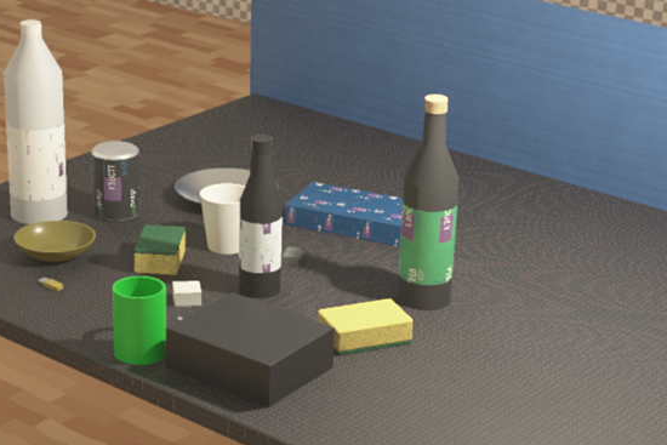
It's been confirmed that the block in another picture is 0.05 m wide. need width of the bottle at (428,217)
0.08 m.
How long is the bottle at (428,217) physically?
0.31 m.
